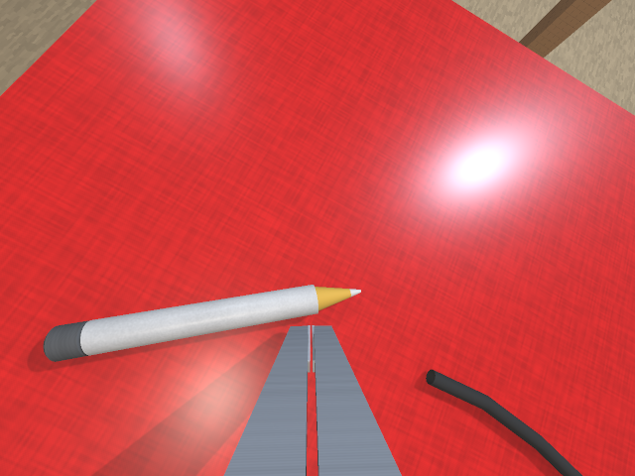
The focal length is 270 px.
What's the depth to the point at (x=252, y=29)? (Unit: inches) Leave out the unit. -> 5.3
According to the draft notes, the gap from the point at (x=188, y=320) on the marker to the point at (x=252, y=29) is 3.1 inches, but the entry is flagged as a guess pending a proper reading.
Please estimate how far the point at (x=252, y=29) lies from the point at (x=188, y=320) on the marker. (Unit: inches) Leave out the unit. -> 5.5
